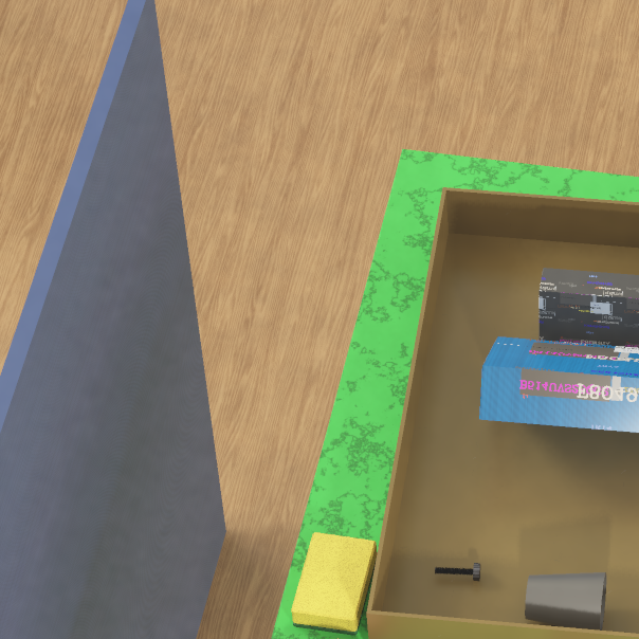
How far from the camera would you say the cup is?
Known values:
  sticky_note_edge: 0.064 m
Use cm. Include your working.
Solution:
True size ≈ 5.6 cm
Edge pixels: (563, 627), (567, 573)
Size in the image = √((567 - 563)² + (627 - 573)²) = 54 px
Focal length ≈ 3660 px
Depth = focal length · true size / size in the image = 3660 · 5.6 / 54 = 379.6 cm
